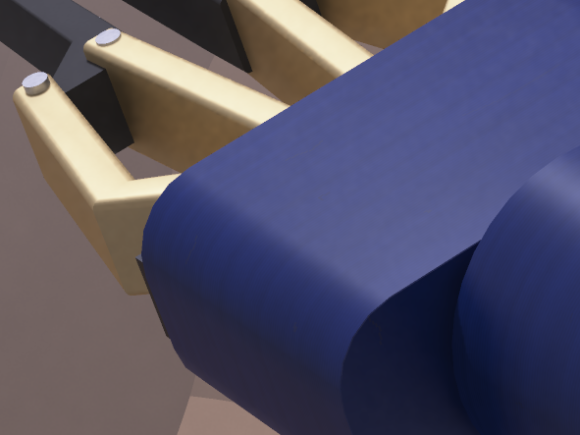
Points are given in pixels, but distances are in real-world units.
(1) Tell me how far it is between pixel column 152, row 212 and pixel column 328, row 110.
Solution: 1.3 inches
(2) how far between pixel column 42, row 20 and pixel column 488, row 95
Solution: 4.7 inches
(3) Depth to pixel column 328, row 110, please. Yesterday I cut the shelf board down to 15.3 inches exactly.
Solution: 29.7 inches
